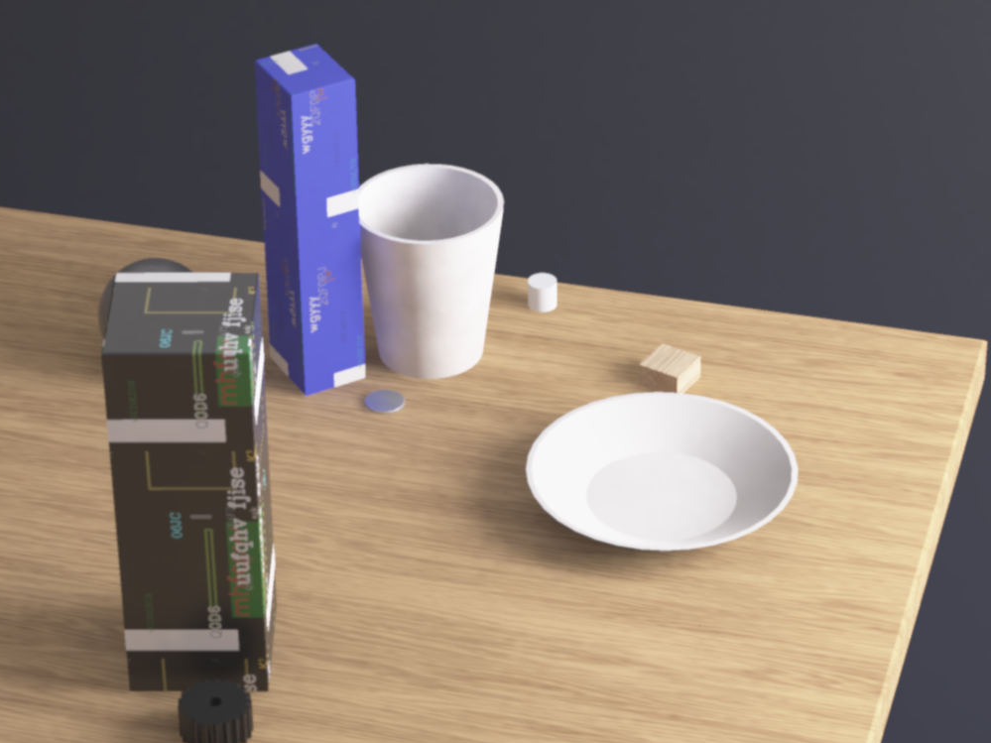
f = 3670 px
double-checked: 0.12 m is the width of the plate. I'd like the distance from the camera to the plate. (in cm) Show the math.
Physical size = 12.0 cm (given)
Edges: (527, 471), (797, 471)
Size in pixels = 797 − 527 = 270 px
Depth = focal length × physical size ÷ size in pixels = 3670 × 12.0 ÷ 270 = 163.1 cm
